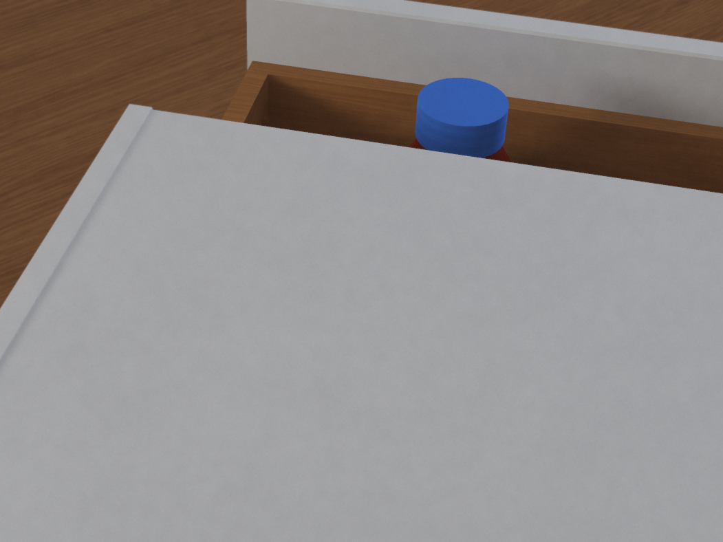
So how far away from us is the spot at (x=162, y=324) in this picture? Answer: Around 34.9 centimeters.
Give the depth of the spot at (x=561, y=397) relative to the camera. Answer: Its depth is about 33.5 centimeters.
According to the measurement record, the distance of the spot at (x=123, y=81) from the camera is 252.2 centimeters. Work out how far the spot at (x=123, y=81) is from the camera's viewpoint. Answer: Depth: 252.2 centimeters.
